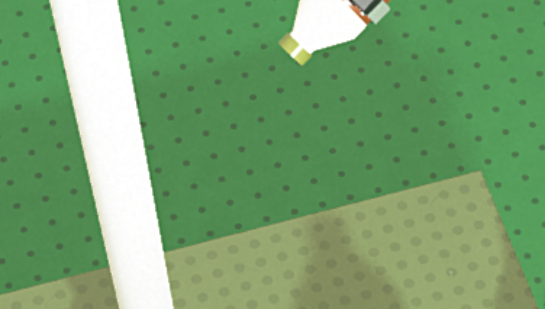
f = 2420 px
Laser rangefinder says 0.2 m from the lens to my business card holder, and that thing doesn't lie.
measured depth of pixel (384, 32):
3.4 m.
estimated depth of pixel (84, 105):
1.79 m.
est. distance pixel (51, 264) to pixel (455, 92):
0.61 m.
